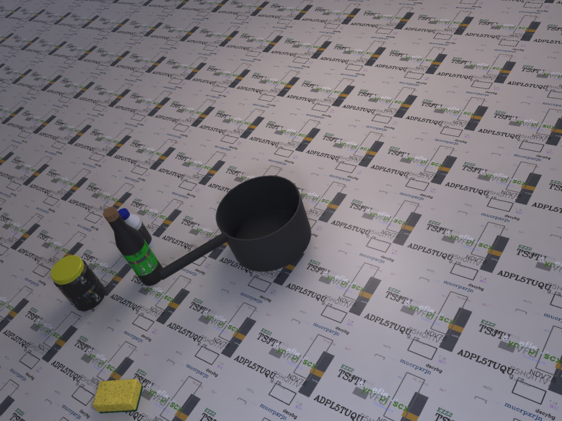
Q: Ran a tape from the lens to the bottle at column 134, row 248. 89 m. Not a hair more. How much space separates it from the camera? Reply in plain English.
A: That 89 m doesn't fit this picture. I'd estimate 1.38 m.
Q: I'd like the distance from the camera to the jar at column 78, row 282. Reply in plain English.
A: 1.4 m from the camera.
